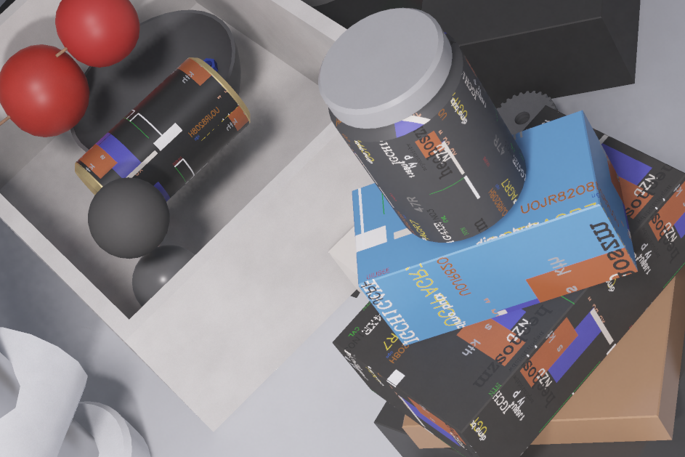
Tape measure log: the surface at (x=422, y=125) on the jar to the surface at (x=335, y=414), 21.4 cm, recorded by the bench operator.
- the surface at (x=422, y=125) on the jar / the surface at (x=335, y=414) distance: 21.4 cm
